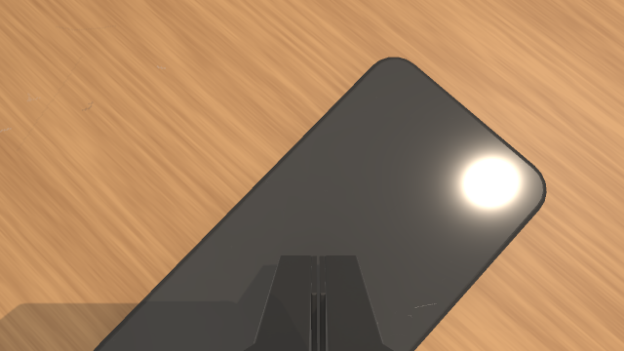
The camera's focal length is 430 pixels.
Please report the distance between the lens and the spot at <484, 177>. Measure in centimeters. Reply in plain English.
Roughly 14.4 cm.
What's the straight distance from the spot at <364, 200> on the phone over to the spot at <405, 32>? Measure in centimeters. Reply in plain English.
Around 6.7 cm.
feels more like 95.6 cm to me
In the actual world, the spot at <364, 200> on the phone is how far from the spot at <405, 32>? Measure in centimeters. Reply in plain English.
6.7 cm or so.
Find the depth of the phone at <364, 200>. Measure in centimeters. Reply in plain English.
Estimated at 14.4 cm.
